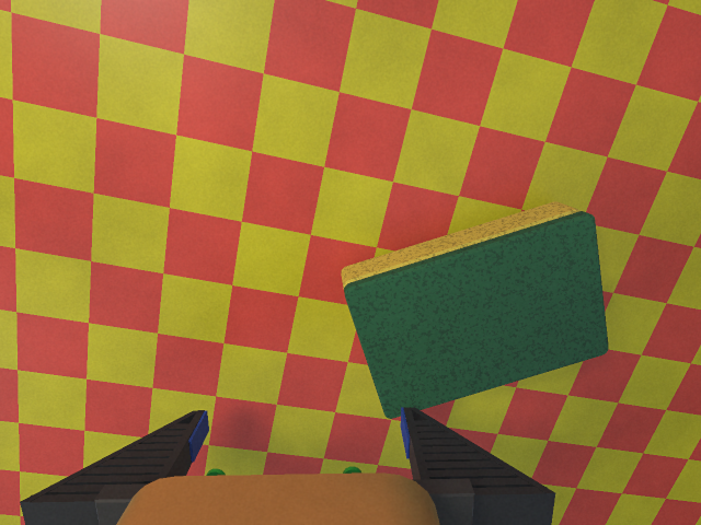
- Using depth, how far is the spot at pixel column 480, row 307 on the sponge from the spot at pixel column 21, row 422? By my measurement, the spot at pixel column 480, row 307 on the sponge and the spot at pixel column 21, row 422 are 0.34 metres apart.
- 0.34 metres.
